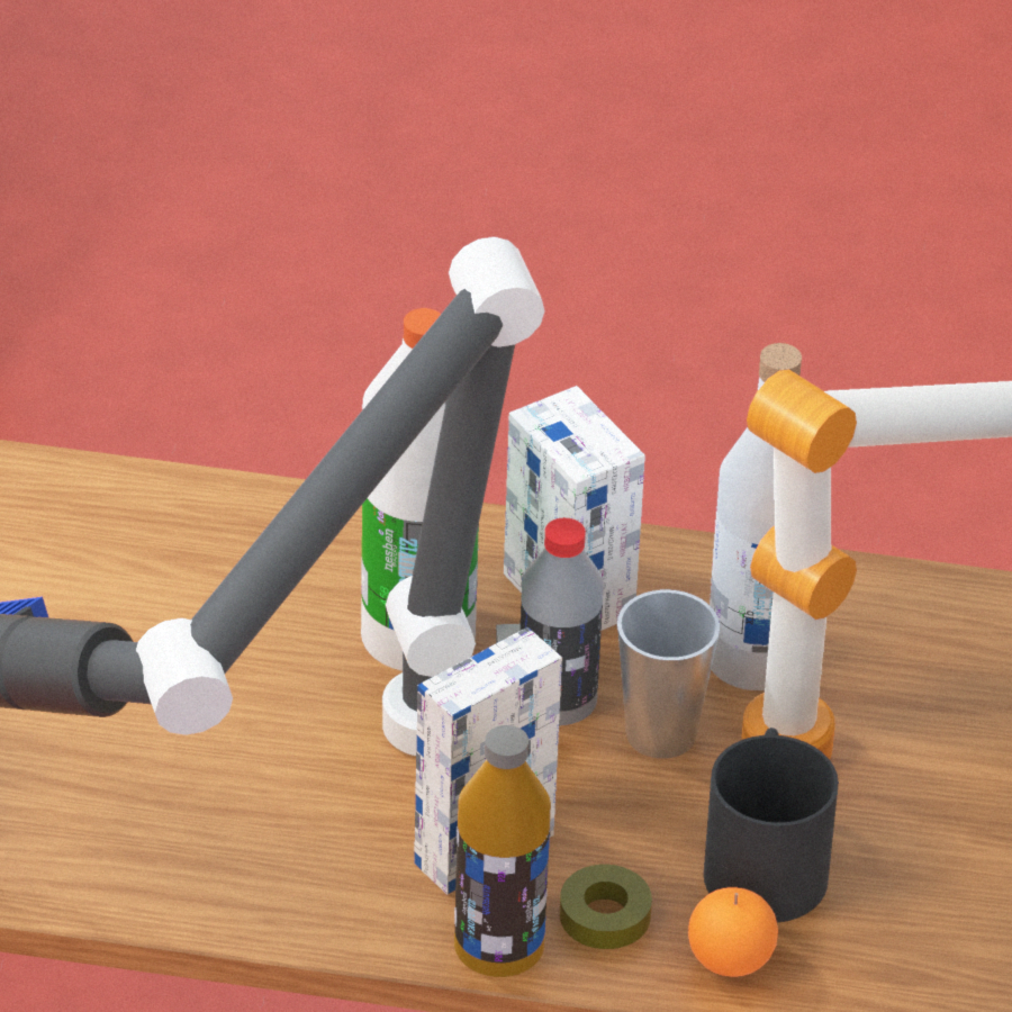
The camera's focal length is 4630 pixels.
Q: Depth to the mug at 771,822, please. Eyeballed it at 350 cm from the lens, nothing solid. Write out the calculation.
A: Physical size ~ 9.0 cm
Edges: (707, 818), (833, 831)
Size in pixels = sqrt((833 - 707)**2 + (831 - 818)**2) = 127 px
Depth = focal length * physical size / size in pixels = 4630 * 9.0 / 127 = 328.1 cm
